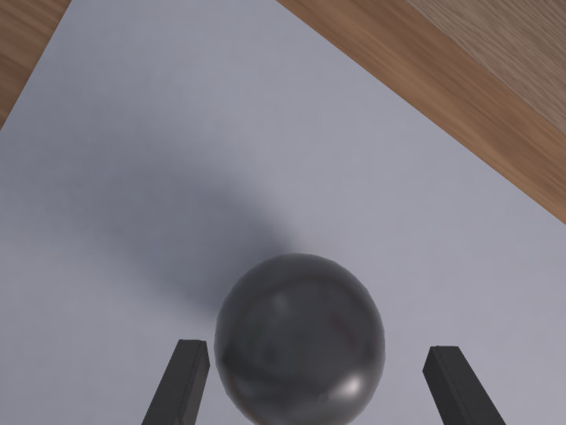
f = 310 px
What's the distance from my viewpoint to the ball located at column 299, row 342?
9.2 cm or so.
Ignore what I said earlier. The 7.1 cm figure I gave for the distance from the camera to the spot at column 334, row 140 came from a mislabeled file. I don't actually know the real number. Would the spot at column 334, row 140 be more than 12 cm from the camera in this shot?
yes
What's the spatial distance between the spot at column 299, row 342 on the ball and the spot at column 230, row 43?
About 12.3 cm, straight-line.
